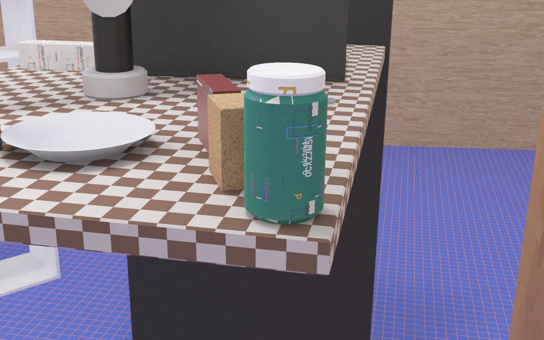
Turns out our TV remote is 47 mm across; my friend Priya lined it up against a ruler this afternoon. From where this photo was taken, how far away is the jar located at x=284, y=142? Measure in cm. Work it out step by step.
Physical size ≈ 6.2 cm
Opposite edges: (244, 143), (325, 143)
Size in pixels = 325 - 244 = 81 px
Focal length ≈ 660 px
Depth = focal length * physical size / size in pixels = 660 * 6.2 / 81 = 50.5 cm
